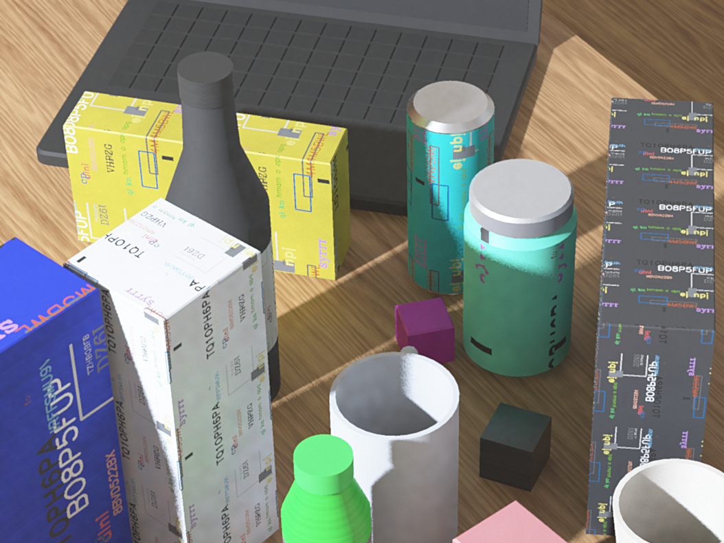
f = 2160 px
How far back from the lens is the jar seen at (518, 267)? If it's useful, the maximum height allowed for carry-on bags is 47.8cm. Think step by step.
Physical span ≈ 6.5 cm
Endpoints: (463, 266), (574, 269)
Apparent span = √((574 − 463)² + (269 − 266)²) = 111 px
Distance from the camera = focal length × physical span ÷ apparent span = 2160 × 6.5 ÷ 111 = 126.5 cm
